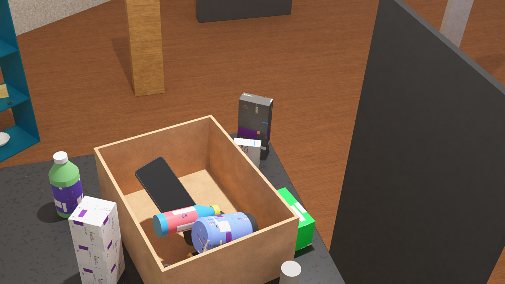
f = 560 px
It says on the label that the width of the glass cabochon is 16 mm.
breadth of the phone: 74 mm
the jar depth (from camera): 1112 mm
